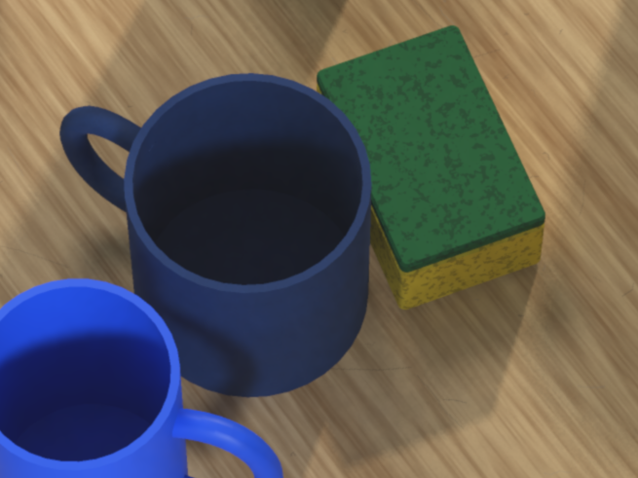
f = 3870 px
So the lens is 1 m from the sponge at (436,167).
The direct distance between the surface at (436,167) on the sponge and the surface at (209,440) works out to 0.1 m.
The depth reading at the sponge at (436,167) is 1 m.
